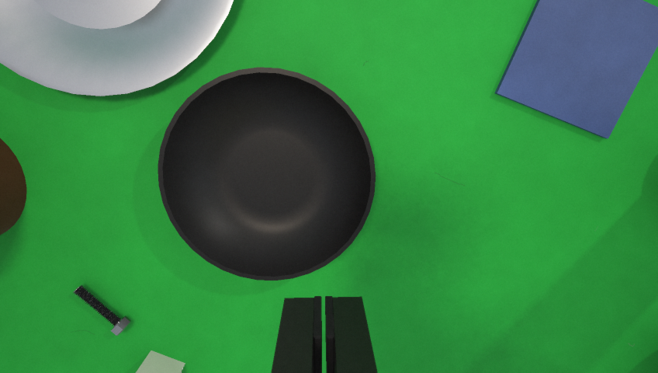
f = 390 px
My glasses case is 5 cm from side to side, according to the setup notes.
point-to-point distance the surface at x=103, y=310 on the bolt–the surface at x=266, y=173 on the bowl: 16 cm.
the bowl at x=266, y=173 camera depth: 27 cm.
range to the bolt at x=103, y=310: 29 cm.
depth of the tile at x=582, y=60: 26 cm.
